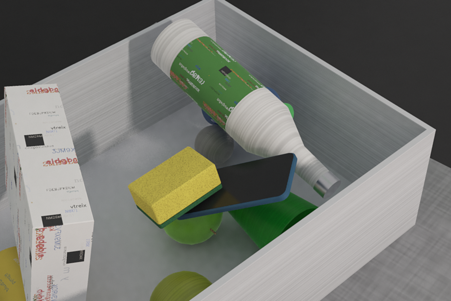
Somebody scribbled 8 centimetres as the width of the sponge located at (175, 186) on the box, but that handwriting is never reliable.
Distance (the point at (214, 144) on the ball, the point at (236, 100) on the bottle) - 14 centimetres
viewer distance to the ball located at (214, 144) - 108 centimetres
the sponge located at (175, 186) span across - 7 centimetres
